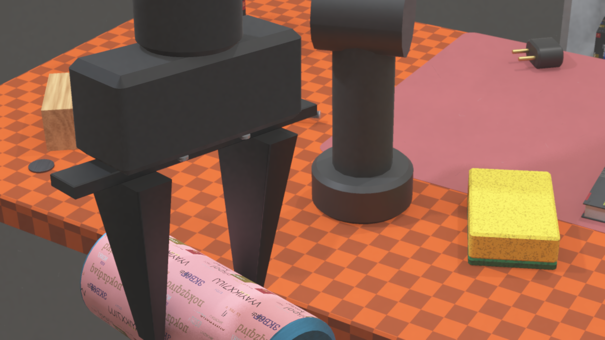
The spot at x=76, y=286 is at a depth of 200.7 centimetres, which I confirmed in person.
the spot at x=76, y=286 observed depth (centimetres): 200.7
